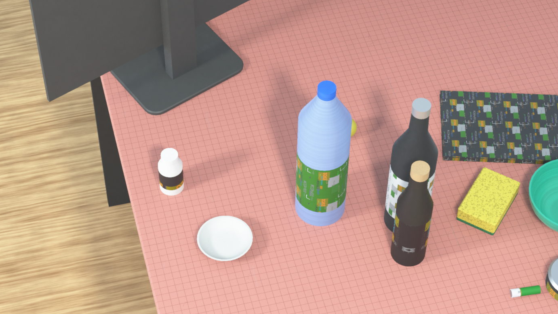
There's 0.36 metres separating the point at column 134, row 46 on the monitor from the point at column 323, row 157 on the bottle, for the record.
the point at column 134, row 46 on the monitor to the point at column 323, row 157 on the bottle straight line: 0.36 metres
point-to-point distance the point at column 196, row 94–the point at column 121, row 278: 0.52 metres
